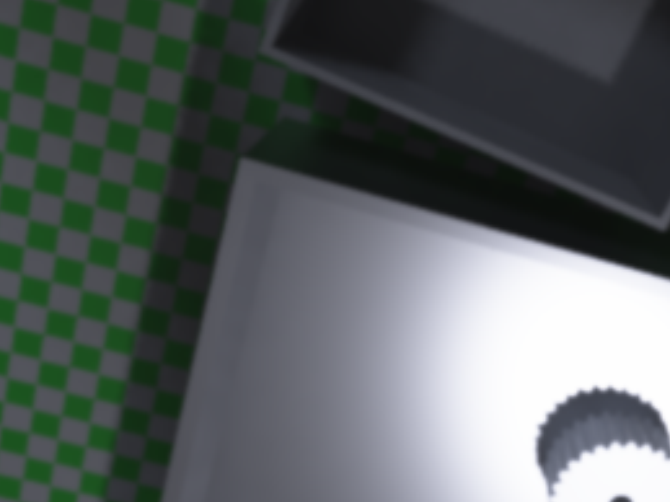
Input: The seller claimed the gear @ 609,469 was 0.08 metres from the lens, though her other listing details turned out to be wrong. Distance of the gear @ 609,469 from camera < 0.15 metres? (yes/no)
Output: no
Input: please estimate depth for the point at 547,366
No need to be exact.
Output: 0.25 metres
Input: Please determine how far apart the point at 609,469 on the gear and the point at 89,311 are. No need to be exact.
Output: 0.17 metres
